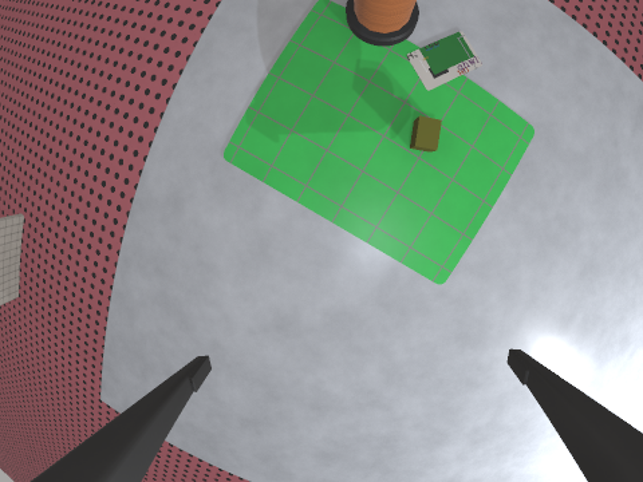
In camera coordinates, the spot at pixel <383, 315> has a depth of 43.9 cm.
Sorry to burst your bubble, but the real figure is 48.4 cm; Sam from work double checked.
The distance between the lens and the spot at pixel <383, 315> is 48.4 cm.
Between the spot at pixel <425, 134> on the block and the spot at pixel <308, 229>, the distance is 20.1 cm.
